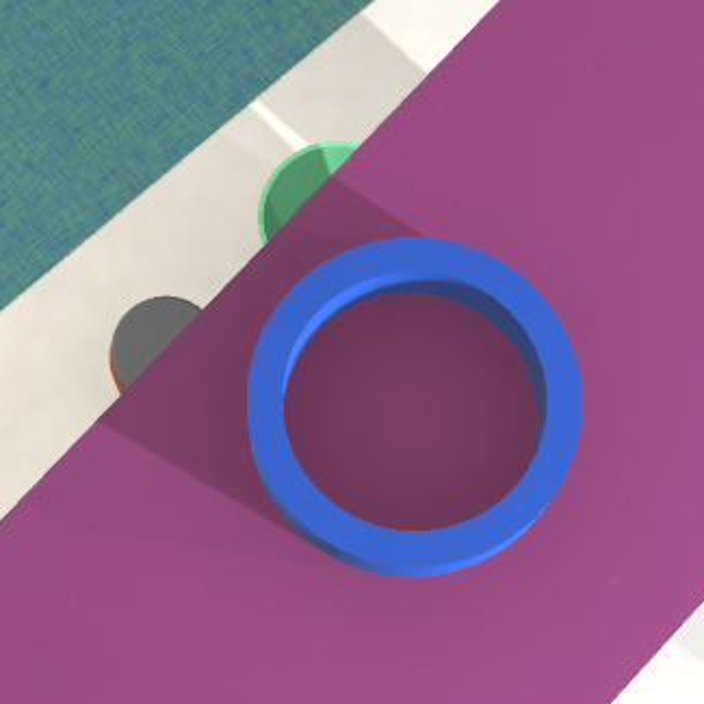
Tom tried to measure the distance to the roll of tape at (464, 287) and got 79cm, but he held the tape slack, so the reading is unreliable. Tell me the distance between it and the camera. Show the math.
True span ≈ 9.5 cm
Edge pixels: (248, 407), (581, 407)
Apparent span = 581 - 248 = 333 px
Focal length ≈ 2100 px
Depth = focal length × true span / apparent span = 2100 × 9.5 / 333 = 59.9 cm
